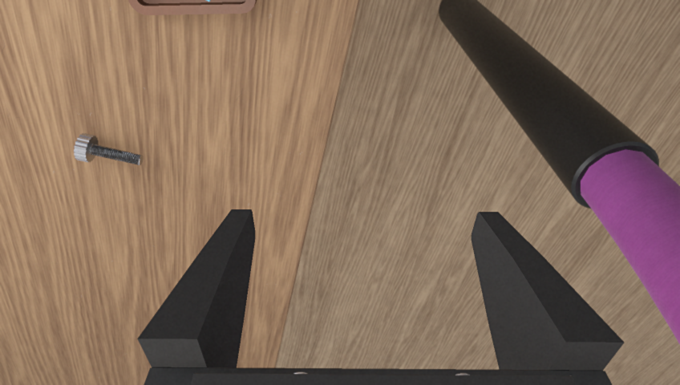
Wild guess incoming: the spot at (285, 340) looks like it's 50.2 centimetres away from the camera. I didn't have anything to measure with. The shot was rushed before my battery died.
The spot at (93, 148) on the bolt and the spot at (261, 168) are 17.2 centimetres apart.
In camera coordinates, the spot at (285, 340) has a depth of 191.7 centimetres.
